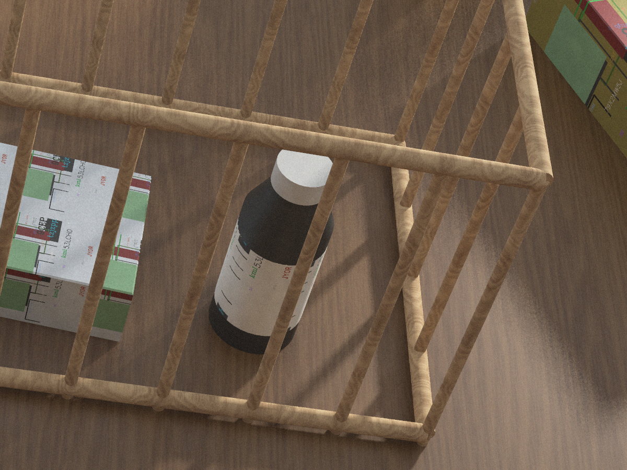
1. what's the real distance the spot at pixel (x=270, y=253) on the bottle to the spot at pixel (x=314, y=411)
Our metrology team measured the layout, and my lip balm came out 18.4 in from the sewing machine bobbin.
3.4 in
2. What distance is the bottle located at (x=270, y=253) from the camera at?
41.5 in
